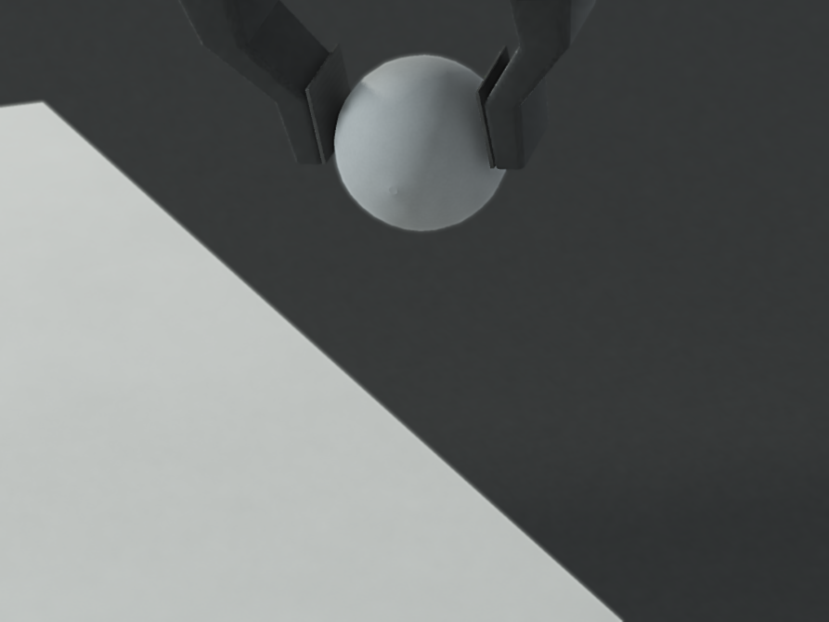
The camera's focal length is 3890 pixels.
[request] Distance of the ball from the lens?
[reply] Approximately 900 mm.
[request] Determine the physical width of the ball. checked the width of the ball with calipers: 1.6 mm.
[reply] I think there's been a mix-up: it looks like 36 mm, not 1.6 mm.
